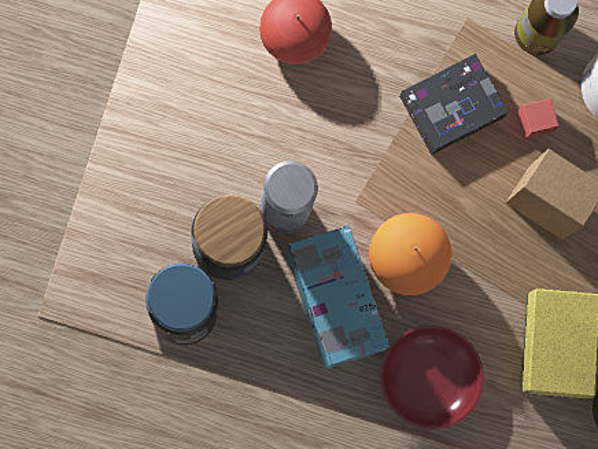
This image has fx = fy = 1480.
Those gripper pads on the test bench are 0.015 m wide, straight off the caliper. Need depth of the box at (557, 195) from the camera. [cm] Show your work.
Actual span ≈ 7.7 cm
Edge pixels: (524, 173), (588, 215)
Apparent span = √((588 - 524)² + (215 - 173)²) = 77 px
Distance from the camera = focal length × actual span / apparent span = 1480 × 7.7 / 77 = 148.0 cm
